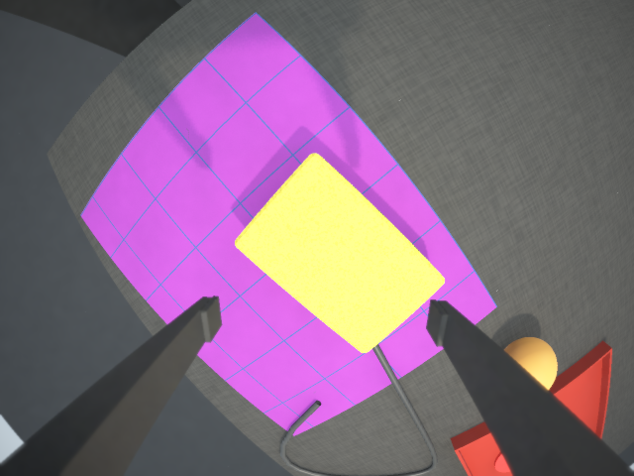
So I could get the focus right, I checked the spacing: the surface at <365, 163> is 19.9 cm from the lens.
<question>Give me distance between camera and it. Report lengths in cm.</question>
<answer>19.9 cm</answer>
